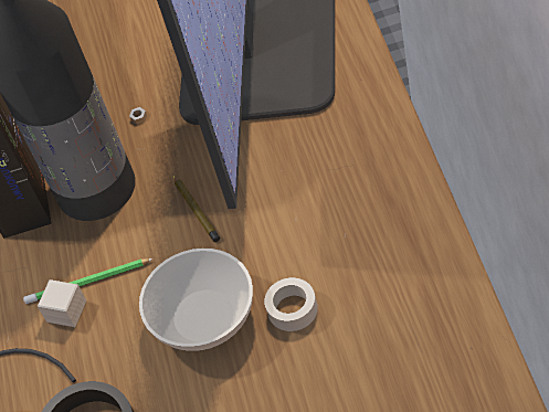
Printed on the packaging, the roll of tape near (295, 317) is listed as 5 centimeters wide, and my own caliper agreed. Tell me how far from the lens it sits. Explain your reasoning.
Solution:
True size: about 5.0 cm (your figure)
Edge pixels: (267, 311), (315, 297)
Size in the image = sqrt((315 - 267)^2 + (311 - 297)^2) = 50 px
Focal length: about 1260 px
Depth = focal length * true size / size in the image = 1260 * 5.0 / 50 = 126.0 cm
